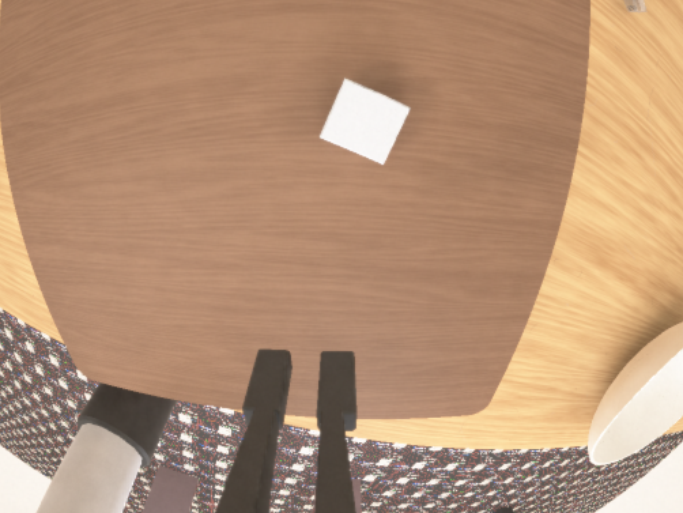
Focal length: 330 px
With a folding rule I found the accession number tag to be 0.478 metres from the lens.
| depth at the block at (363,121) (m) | 0.12 |
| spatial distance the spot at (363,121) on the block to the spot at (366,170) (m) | 0.03 |
